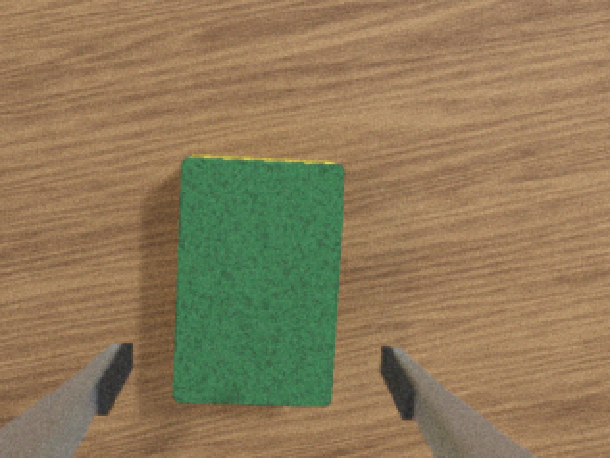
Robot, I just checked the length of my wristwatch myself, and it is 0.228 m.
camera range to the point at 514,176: 0.239 m
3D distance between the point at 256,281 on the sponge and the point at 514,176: 0.117 m
